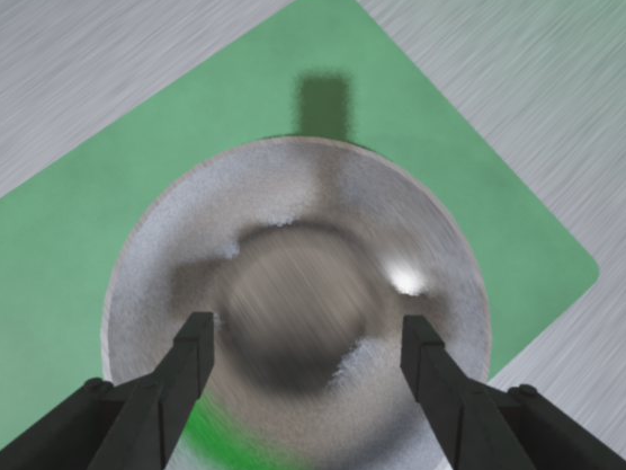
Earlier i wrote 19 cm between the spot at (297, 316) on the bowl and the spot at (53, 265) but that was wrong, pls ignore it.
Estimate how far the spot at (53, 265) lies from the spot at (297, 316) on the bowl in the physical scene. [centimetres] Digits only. 13.8
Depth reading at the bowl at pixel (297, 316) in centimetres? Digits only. 20.8
